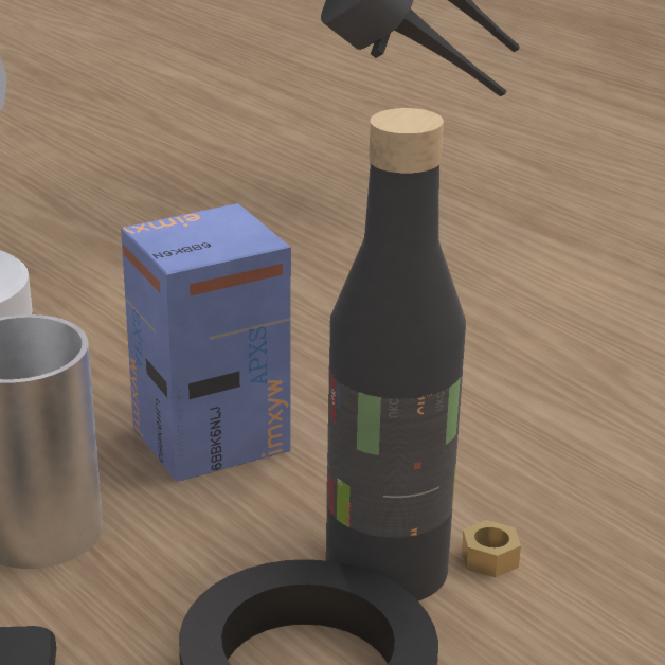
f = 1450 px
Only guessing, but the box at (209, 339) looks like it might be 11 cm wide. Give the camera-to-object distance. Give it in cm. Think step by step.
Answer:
Real span ≈ 9.2 cm
Opposite edges: (128, 347), (291, 337)
Span in pixels = sqrt((291 - 128)^2 + (347 - 337)^2) = 163 px
Depth = focal length * real span / span in pixels = 1450 * 9.2 / 163 = 81.8 cm
